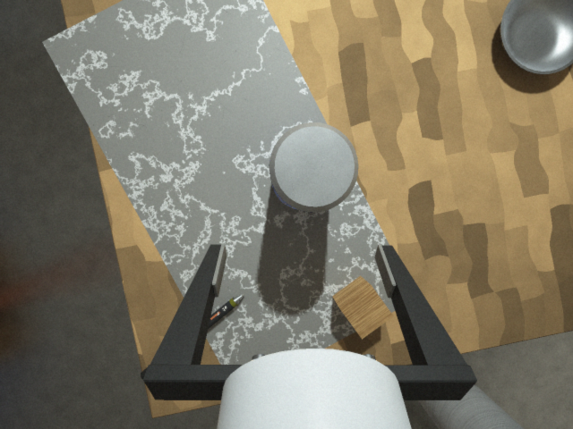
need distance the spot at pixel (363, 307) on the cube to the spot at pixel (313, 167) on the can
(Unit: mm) 166
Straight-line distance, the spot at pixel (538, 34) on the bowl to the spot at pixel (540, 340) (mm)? 1396
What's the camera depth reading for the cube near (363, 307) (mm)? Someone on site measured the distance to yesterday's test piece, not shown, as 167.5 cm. 306
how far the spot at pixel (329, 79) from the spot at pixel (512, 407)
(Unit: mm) 1597
